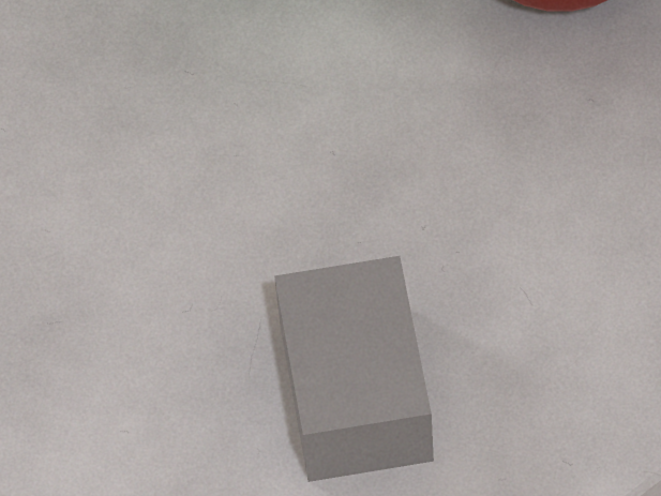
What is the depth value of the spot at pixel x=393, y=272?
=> about 105.2 centimetres
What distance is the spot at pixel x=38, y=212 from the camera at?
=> about 109.9 centimetres
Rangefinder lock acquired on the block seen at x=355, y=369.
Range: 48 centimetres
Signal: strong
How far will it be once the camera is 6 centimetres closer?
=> 42 centimetres
